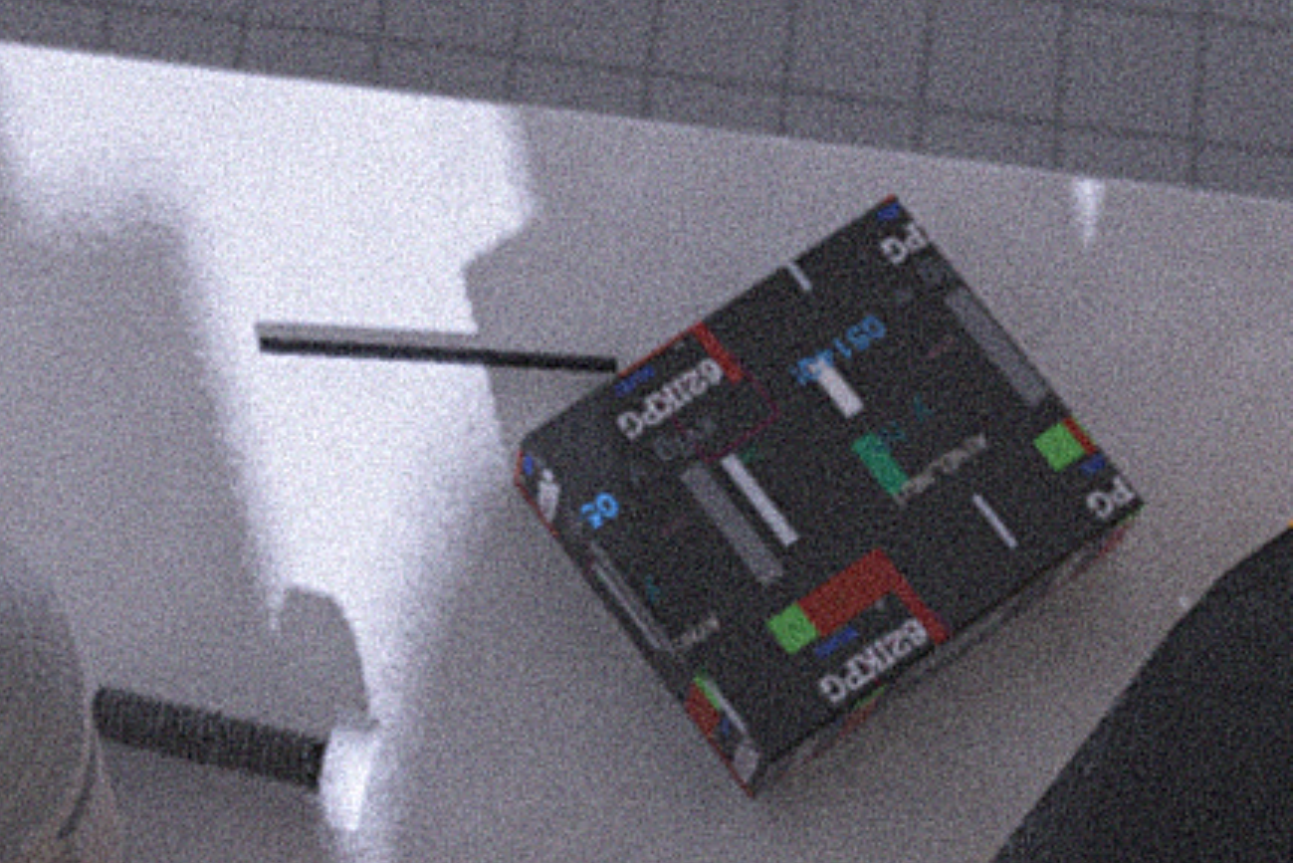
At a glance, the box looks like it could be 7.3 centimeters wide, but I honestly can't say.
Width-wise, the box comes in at 7.9 centimeters.
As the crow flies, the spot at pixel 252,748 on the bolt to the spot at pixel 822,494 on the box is 10.1 centimeters.
